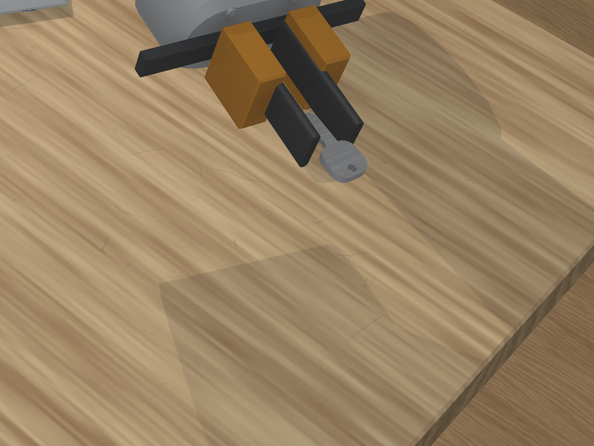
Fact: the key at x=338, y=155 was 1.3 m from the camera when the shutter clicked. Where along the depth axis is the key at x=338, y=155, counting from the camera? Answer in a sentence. It's 1.3 m, as stated.
